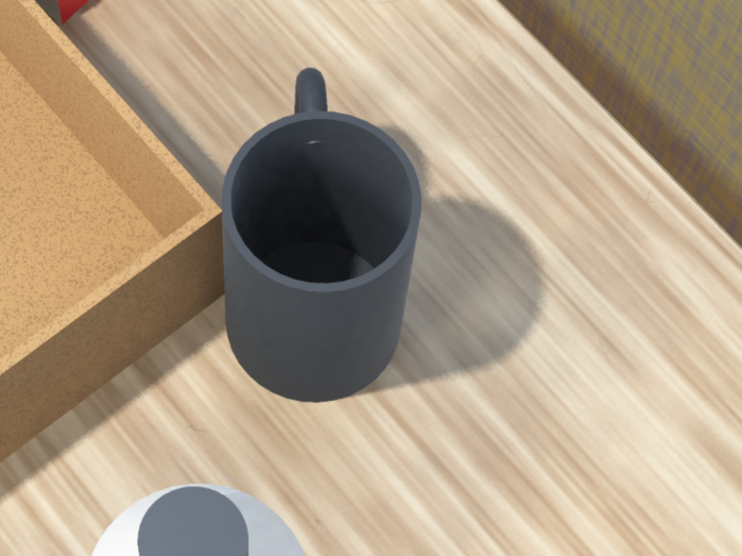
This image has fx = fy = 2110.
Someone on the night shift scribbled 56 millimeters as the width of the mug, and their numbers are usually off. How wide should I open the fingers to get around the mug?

It's about 64 millimeters across.

